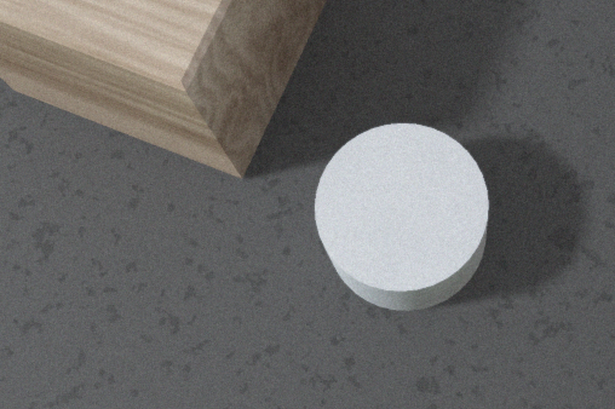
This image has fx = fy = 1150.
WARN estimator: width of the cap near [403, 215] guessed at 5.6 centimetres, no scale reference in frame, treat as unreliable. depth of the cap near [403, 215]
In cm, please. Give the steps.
Actual size ≈ 3.6 cm
Endpoints: (328, 254), (482, 177)
Apparent size = sqrt((482 - 328)^2 + (254 - 177)^2) = 172 px
Depth = focal length * actual size / apparent size = 1150 * 3.6 / 172 = 24.1 cm
